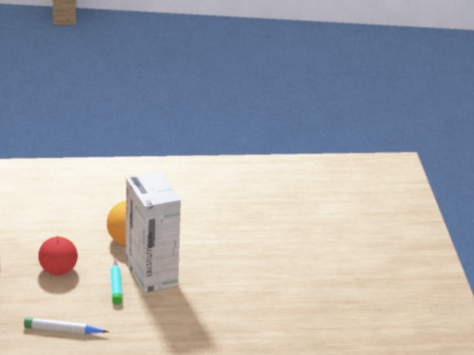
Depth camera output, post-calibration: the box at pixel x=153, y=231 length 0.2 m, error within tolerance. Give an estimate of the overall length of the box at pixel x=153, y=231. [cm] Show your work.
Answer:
Real size = 20.0 cm (from the question)
No estimate is needed, so the answer is 20.0 cm.
